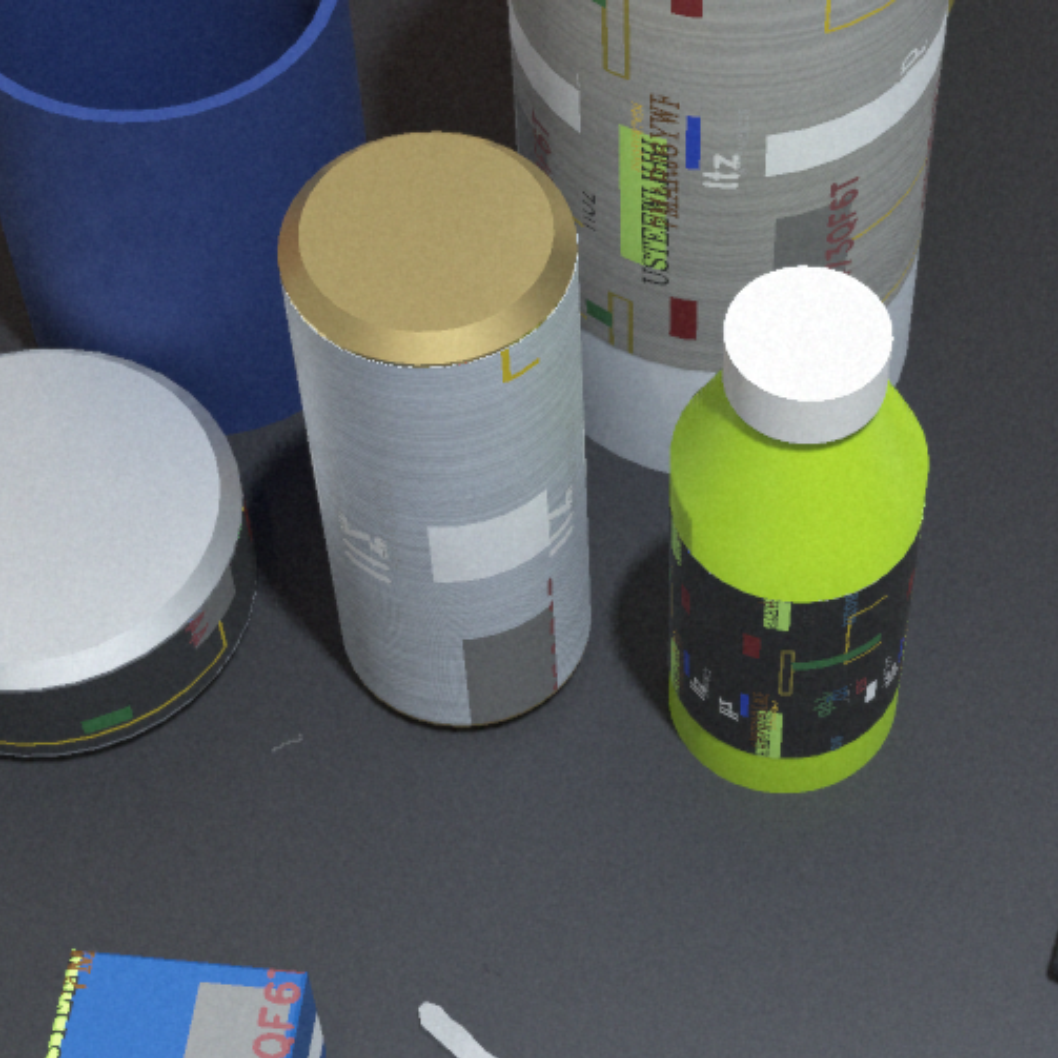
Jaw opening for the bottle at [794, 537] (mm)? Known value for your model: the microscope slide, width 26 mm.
47 mm
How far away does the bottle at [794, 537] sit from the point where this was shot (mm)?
540 mm
